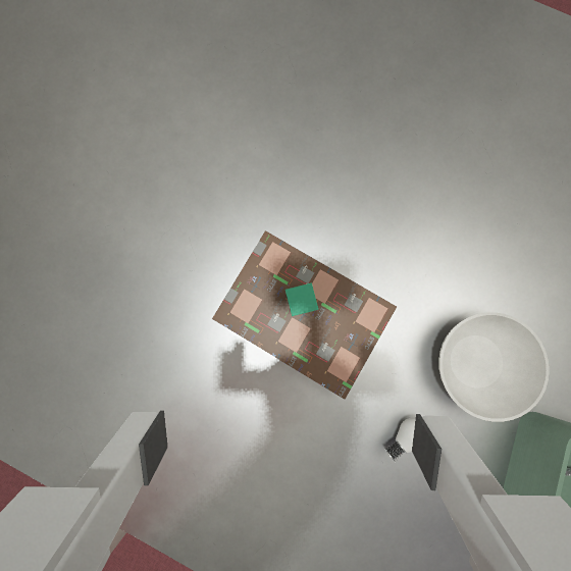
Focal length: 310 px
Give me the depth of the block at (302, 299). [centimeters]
Approx. 32.9 cm
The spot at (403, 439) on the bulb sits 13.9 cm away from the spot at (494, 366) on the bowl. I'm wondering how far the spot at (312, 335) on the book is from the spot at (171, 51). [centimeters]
Approx. 41.3 cm
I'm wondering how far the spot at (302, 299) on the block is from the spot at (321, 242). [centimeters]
Approx. 9.4 cm
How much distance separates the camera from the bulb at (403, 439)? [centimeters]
Approx. 34.1 cm
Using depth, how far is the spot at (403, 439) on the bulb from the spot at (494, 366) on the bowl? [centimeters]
13.9 cm
